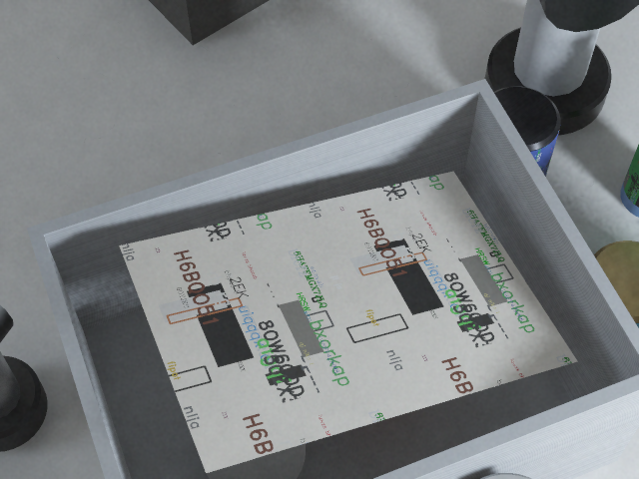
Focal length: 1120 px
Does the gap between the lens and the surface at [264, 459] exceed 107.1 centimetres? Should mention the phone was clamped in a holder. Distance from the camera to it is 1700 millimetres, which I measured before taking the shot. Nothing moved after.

yes

